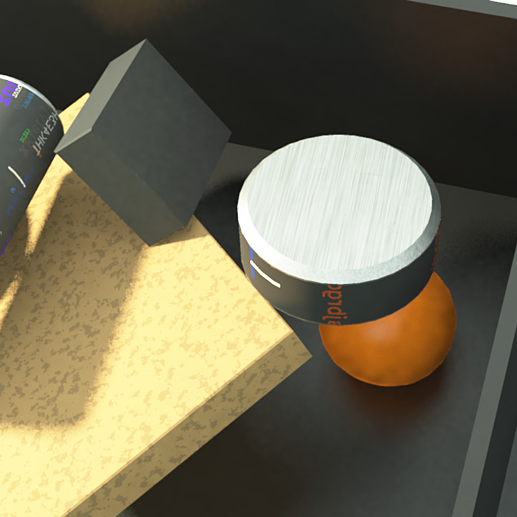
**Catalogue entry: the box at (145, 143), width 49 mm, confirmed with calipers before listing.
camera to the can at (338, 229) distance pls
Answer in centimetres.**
That's 40.2 cm.

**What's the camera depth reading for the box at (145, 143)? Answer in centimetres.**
43.6 cm from the camera.

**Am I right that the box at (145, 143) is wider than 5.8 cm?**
No.

